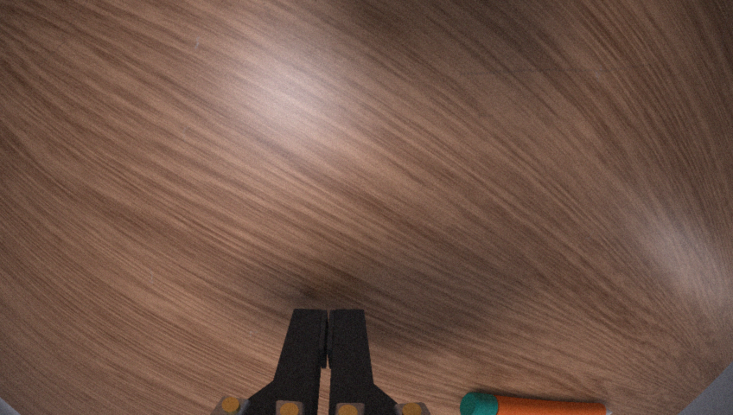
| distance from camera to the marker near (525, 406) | 0.139 metres |
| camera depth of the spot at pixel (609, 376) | 0.152 metres |
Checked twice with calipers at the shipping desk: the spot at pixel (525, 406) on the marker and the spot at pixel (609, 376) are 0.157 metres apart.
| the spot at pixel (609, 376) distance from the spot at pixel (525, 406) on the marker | 0.157 metres |
